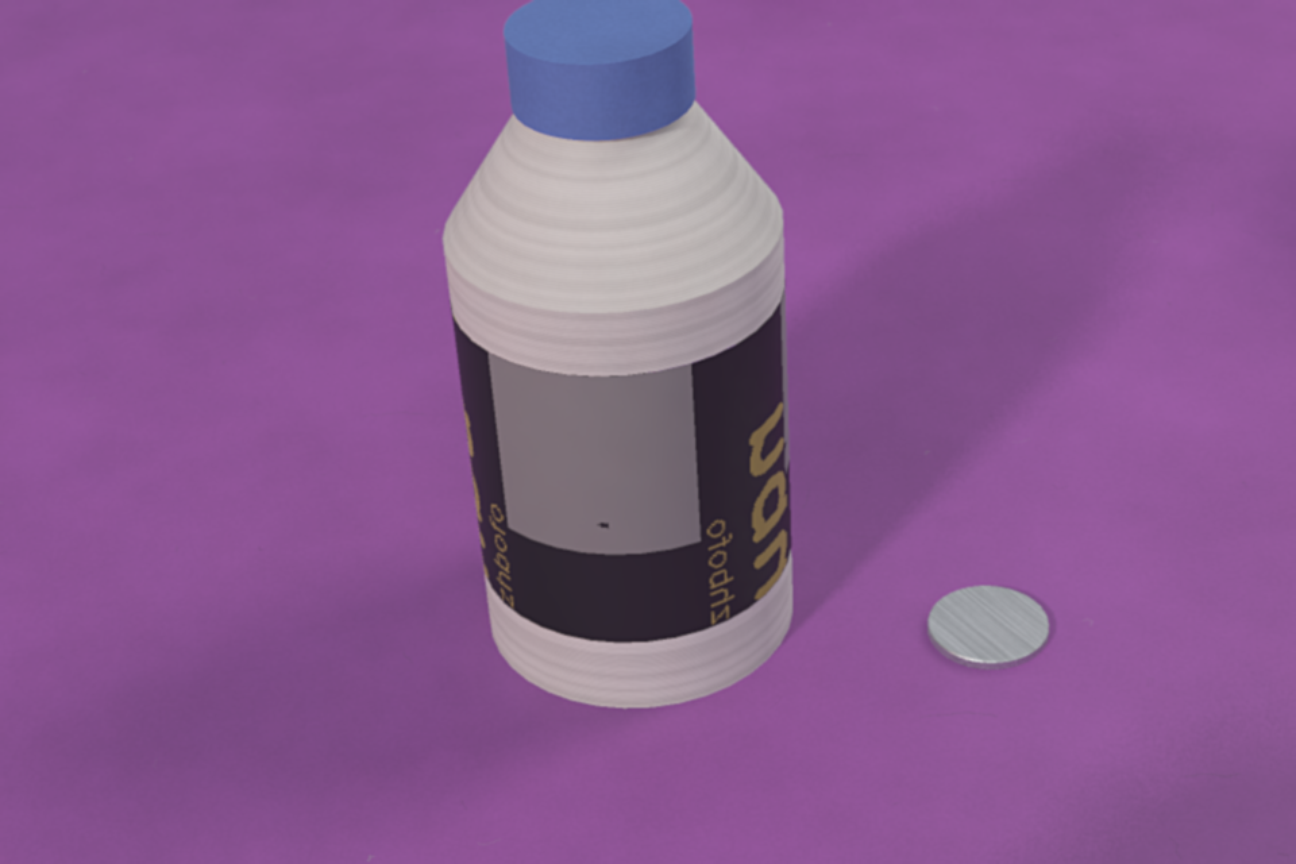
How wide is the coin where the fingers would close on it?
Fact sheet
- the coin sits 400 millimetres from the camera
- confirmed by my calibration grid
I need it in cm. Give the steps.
Depth = 40.0 cm (your figure)
Edge pixels: (928, 627), (1048, 627)
Size in the image = 1048 − 928 = 120 px
Focal length ≈ 2220 px
Physical size = depth × size in the image ÷ focal length = 40.0 × 120 ÷ 2220 = 2.2 cm
